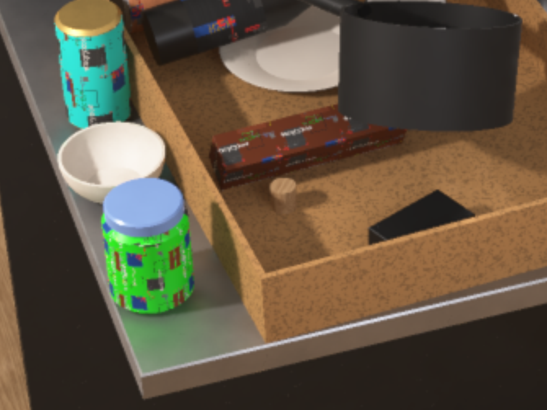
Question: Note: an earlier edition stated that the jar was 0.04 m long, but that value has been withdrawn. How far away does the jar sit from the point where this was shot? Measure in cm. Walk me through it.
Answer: Real span ≈ 12.3 cm
Endpoints: (141, 178), (153, 313)
Apparent span = √((153 − 141)² + (313 − 178)²) = 136 px
Focal length ≈ 2720 px
Depth = focal length × real span ÷ apparent span = 2720 × 12.3 ÷ 136 = 246.0 cm
